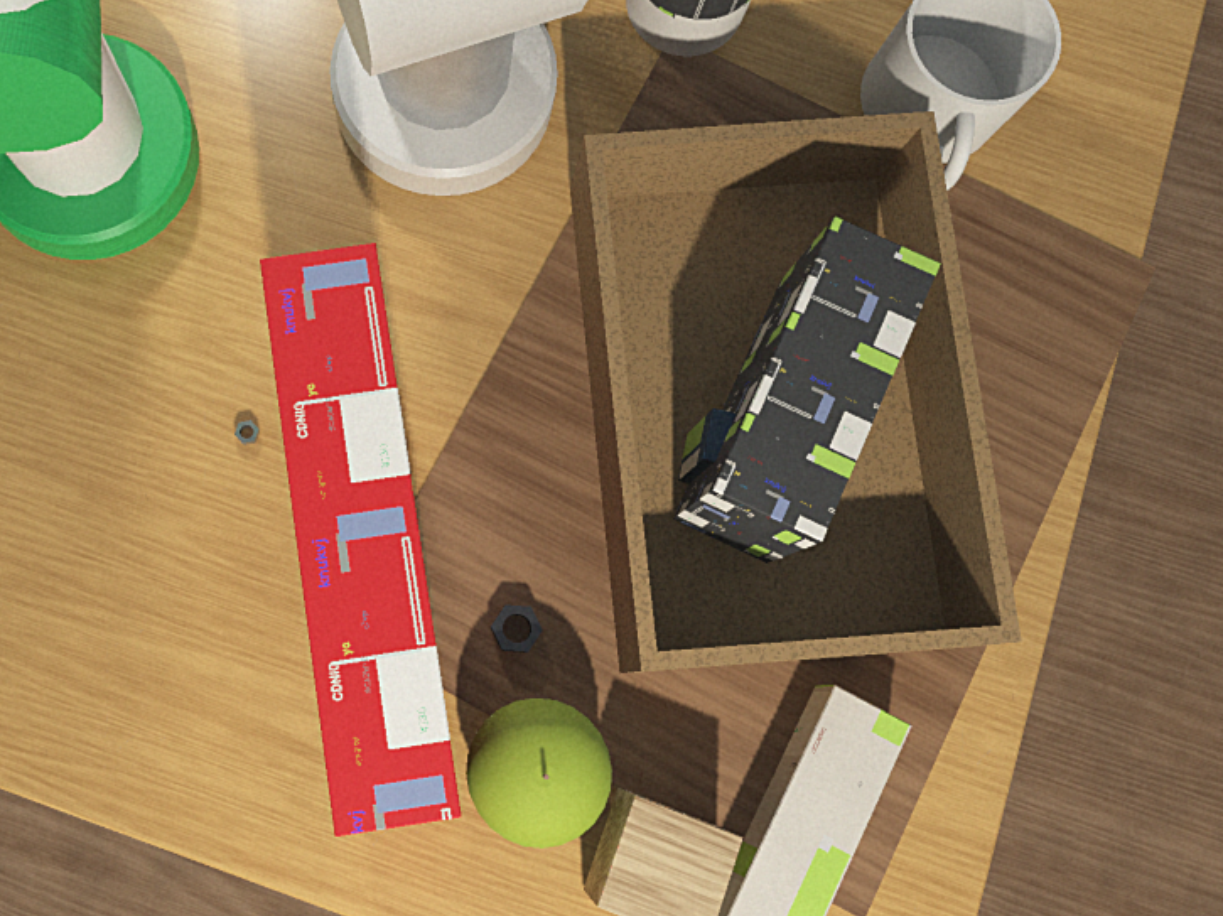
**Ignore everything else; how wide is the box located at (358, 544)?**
53mm

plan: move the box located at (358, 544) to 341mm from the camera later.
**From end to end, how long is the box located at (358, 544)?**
256mm

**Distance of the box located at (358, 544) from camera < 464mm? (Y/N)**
N

